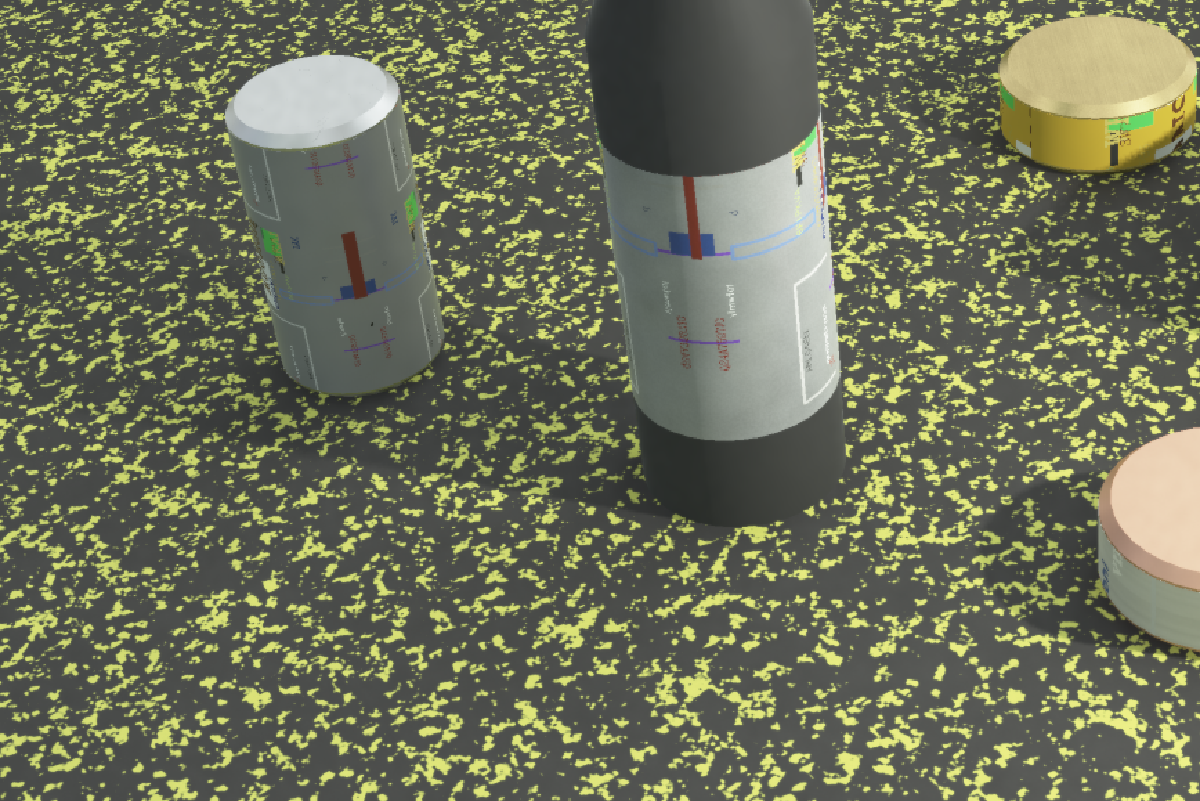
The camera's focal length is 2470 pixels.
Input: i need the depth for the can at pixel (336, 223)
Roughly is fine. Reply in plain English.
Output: Looks like 0.92m.
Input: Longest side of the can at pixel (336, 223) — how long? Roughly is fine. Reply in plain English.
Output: Roughly 0.13m.
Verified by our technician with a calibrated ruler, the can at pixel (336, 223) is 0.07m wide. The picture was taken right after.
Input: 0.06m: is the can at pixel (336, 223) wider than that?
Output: yes
